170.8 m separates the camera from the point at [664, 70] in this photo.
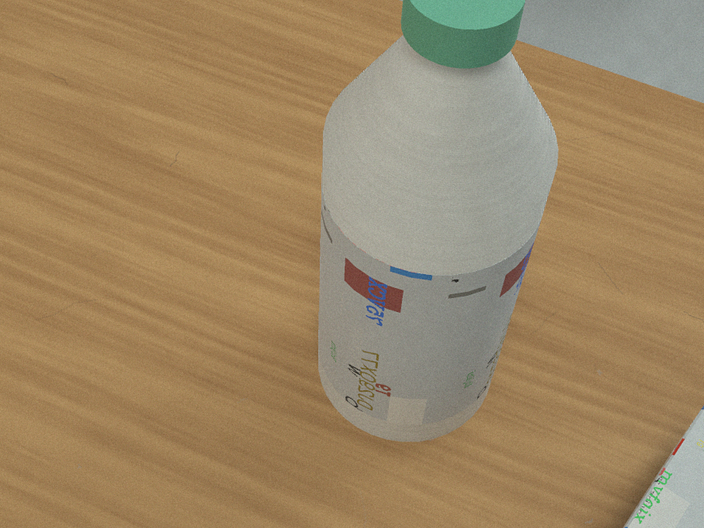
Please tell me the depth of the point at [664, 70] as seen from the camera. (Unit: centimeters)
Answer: About 170.8 cm, going by the photo. Is 170.8 m a typo?
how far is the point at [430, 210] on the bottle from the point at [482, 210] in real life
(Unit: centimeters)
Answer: 1.4 cm
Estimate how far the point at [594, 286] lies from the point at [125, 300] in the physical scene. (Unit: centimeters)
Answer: 19.2 cm
